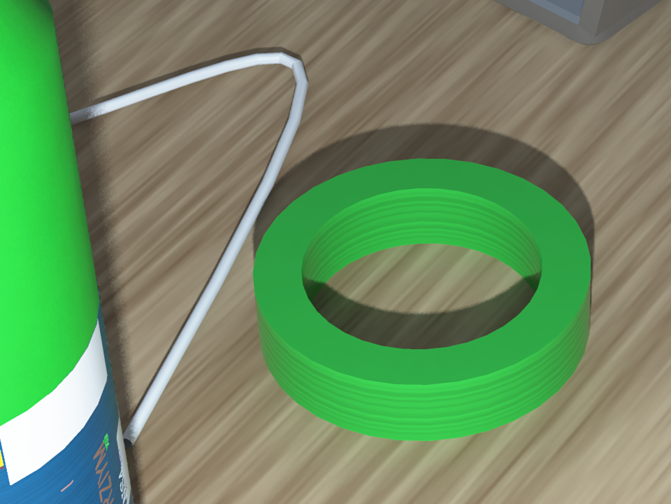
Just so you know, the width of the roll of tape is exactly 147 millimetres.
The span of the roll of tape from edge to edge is 147 millimetres.
